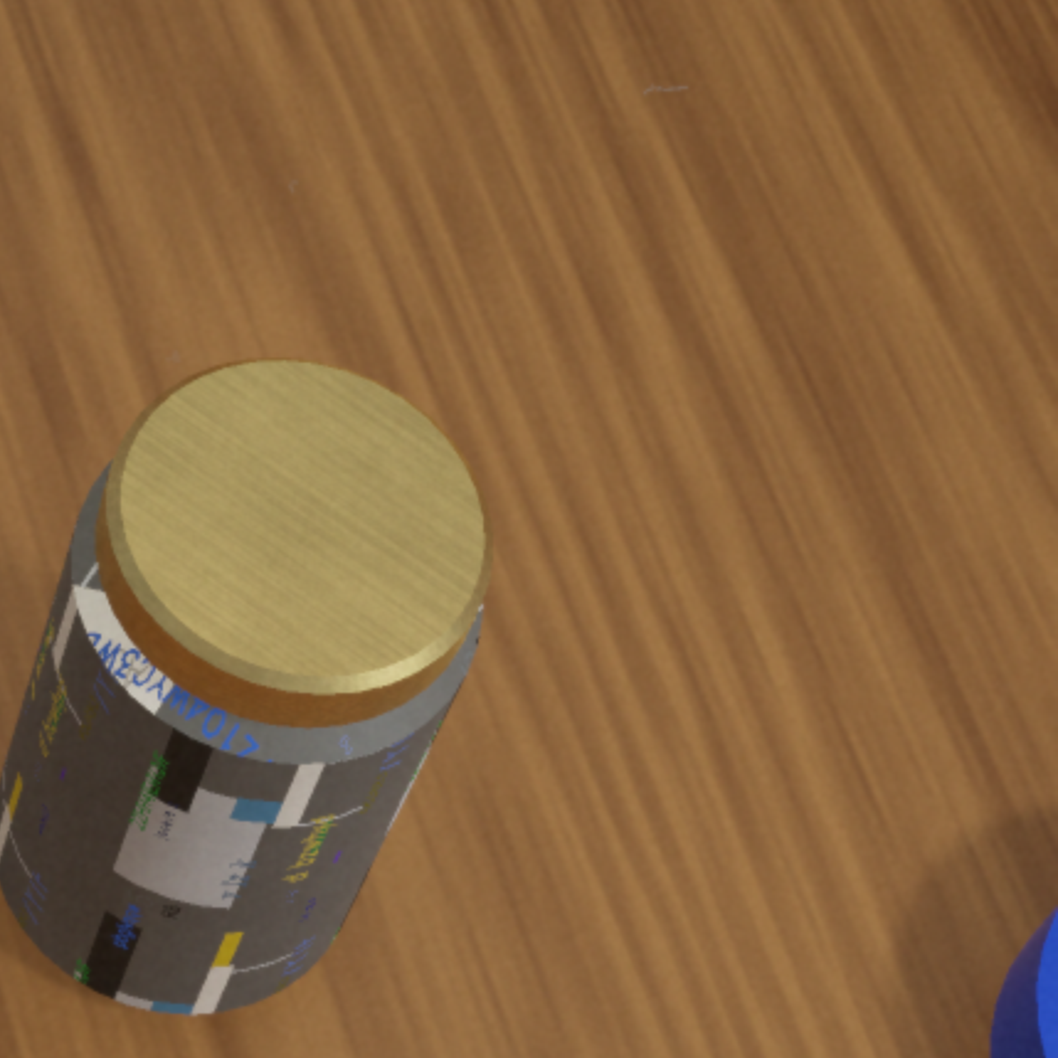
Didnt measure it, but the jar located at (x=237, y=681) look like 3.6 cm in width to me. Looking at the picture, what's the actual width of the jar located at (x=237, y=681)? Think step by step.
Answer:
Distance ≈ 62.0 cm
Edges: (54, 596), (415, 774)
Span in pixels = √((415 - 54)² + (774 - 596)²) = 402 px
Focal length ≈ 3790 px
Physical span = distance × span in pixels / focal length = 62.0 × 402 / 3790 = 6.6 cm
